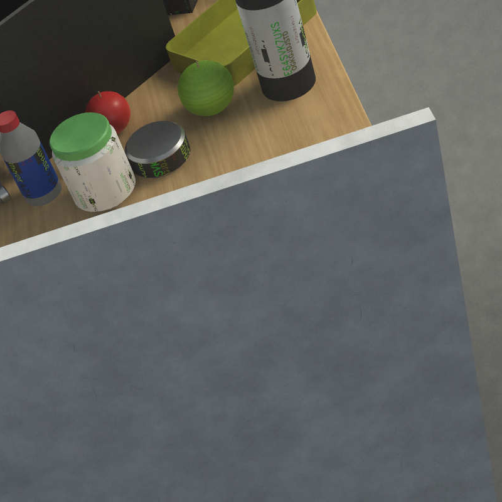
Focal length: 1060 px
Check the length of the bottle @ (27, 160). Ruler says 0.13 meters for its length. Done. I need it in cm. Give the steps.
Real size = 13.0 cm, as given
No estimate is needed, so the answer is 13.0 cm.
